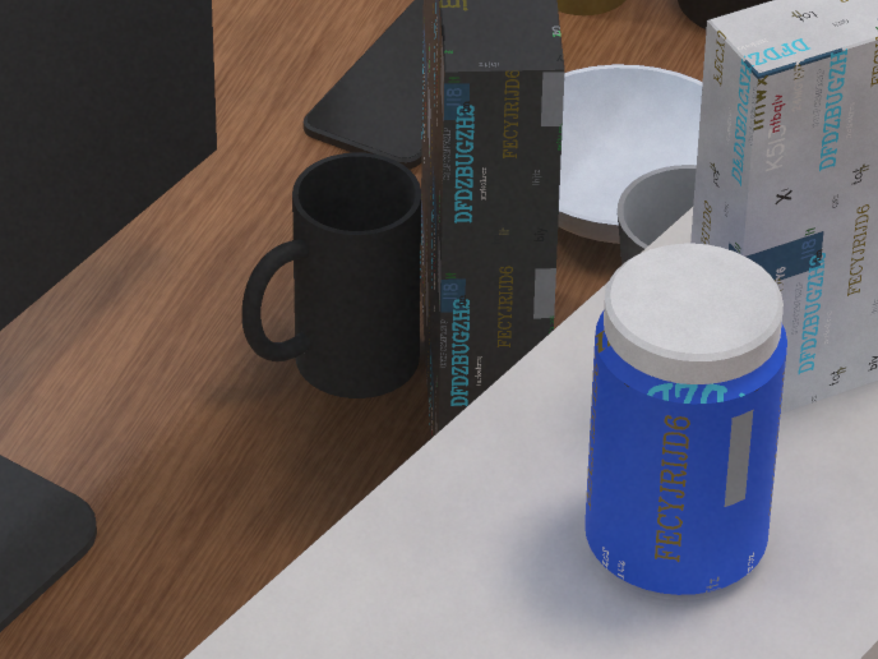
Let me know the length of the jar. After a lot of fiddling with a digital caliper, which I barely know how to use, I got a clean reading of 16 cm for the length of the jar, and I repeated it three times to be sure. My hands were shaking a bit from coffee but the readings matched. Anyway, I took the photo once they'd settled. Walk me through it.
Actual span ≈ 16.0 cm (your figure)
No estimate is needed, so the answer is 16.0 cm.
